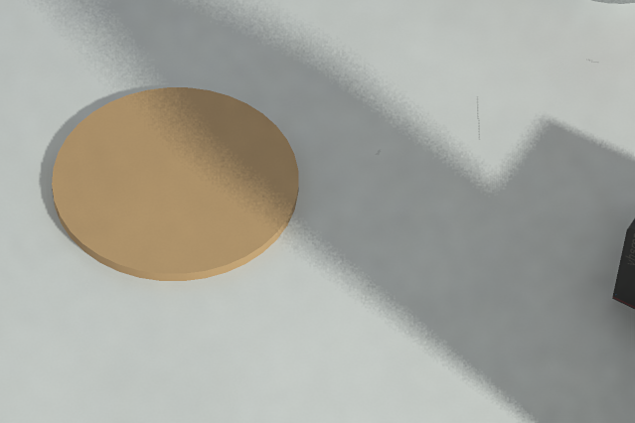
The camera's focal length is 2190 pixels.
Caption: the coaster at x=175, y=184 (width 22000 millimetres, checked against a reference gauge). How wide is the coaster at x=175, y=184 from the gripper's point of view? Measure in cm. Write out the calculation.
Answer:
22000 millimetres can't be right, so I'll go by the picture.
Distance from the camera ~ 75.8 cm
Endpoints: (52, 184), (297, 184)
Size in the image = 297 - 52 = 245 px
Physical size = distance from the camera * size in the image / focal length = 75.8 * 245 / 2190 = 8.5 cm
